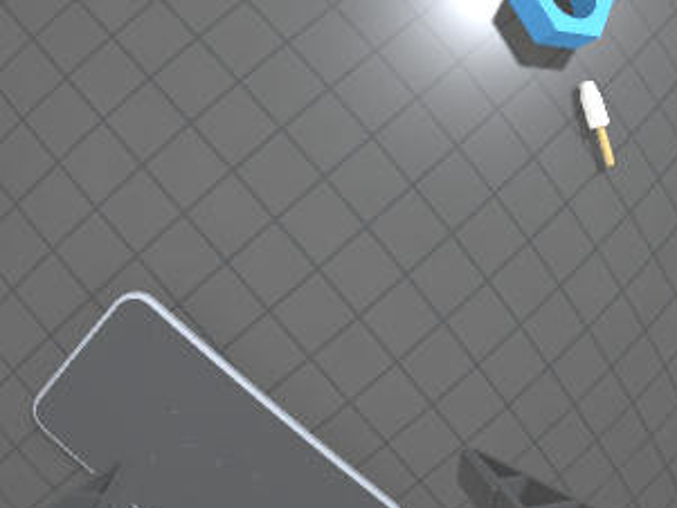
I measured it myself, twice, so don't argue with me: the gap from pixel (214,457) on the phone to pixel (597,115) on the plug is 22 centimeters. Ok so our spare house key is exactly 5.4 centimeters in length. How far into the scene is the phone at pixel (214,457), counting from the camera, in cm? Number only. 21.4
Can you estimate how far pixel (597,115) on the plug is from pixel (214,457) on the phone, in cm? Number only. 22
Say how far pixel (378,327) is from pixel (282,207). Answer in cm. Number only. 6.2
